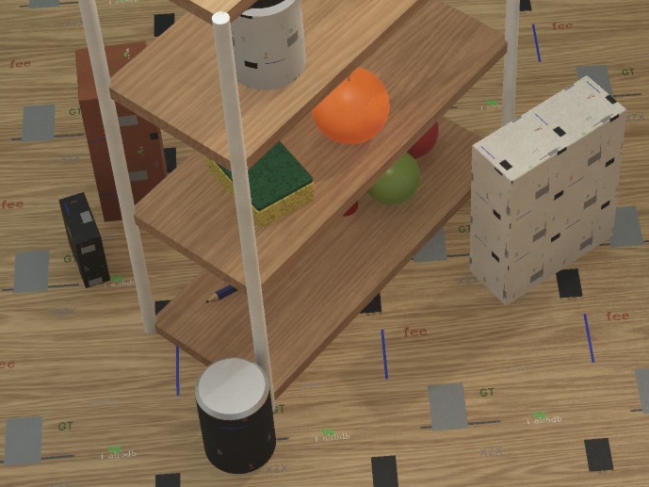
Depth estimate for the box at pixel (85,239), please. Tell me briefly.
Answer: Estimated at 2.07 metres.
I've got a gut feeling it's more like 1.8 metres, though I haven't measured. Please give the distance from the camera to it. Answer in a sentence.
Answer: The camera is 2.07 metres from the box at pixel (85,239).
